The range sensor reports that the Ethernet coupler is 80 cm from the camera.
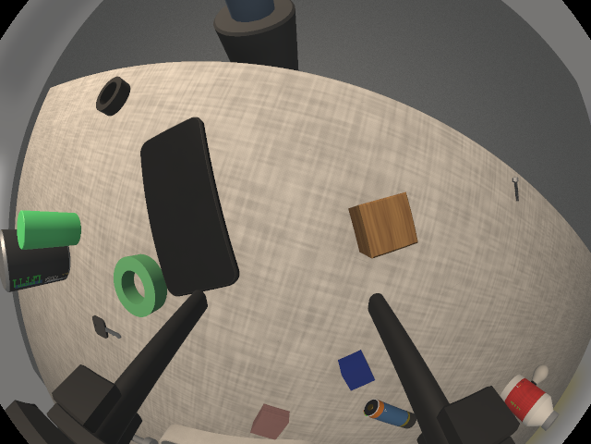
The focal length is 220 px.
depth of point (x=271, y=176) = 16.4 cm.
